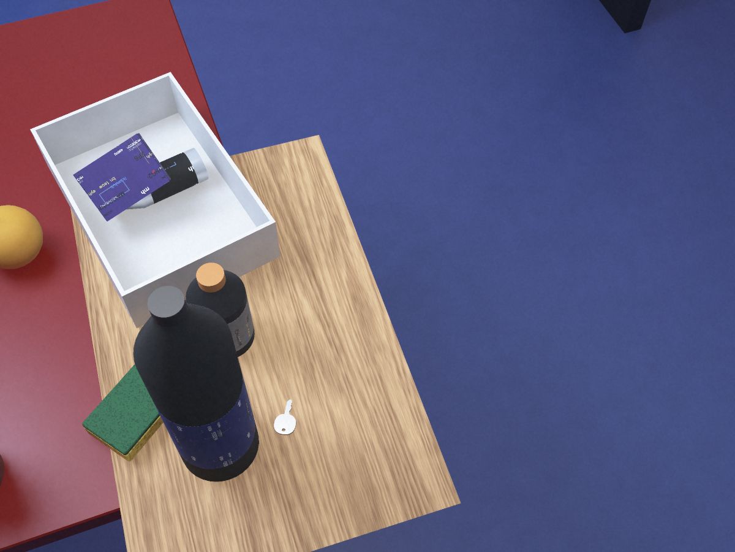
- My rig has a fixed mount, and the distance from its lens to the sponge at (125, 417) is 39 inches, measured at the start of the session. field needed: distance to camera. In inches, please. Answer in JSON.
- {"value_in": 39}
